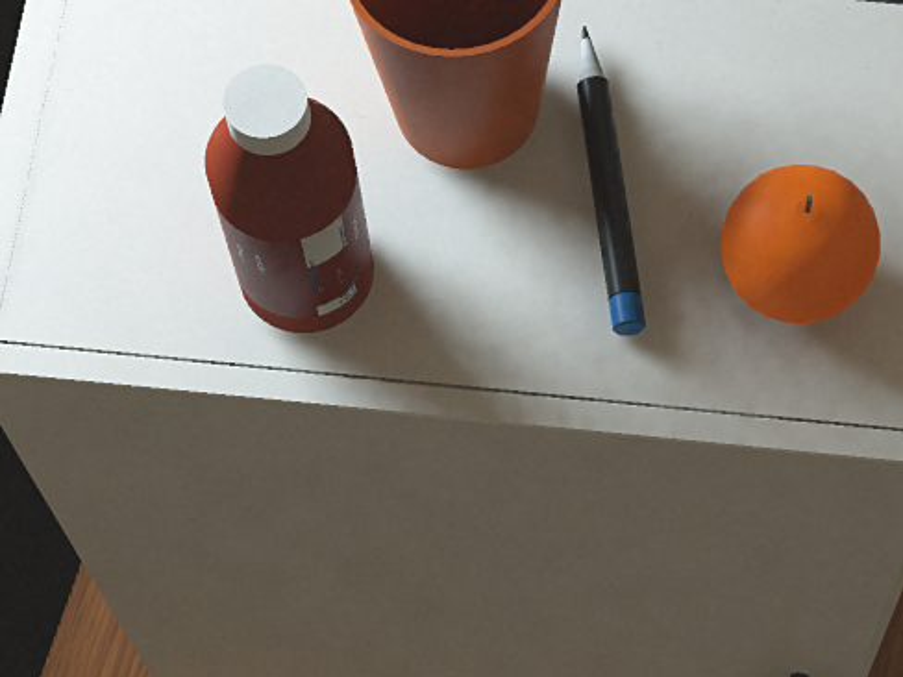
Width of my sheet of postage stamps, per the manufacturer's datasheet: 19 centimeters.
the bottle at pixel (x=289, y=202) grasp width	5.4 centimeters
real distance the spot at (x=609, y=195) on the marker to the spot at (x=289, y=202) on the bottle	15.8 centimeters
